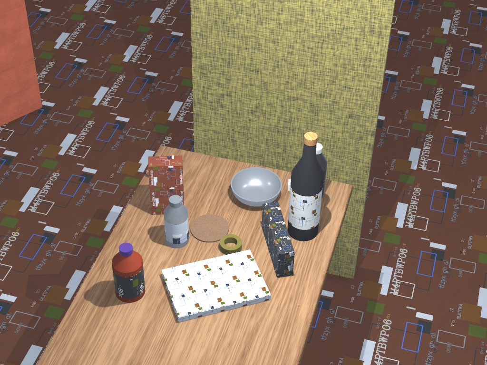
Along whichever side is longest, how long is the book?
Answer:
Maybe 22 cm.
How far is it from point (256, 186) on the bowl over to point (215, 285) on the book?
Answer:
About 36 cm.
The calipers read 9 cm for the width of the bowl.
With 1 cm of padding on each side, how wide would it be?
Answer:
That comes to 11 cm.
